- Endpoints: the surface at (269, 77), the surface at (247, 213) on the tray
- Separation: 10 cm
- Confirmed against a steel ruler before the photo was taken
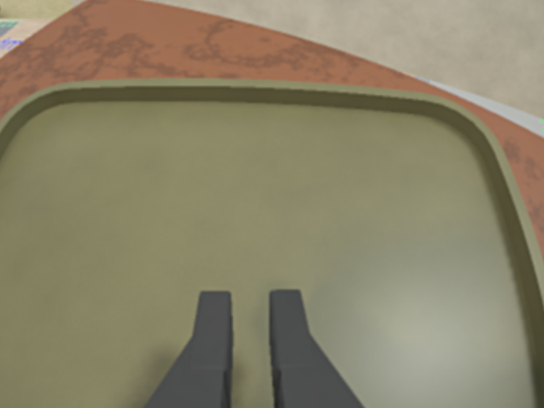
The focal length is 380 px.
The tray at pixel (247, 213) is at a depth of 16 cm.
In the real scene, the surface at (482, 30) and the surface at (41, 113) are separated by 57 cm, point to point.
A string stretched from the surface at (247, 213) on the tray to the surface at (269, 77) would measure 10 cm.
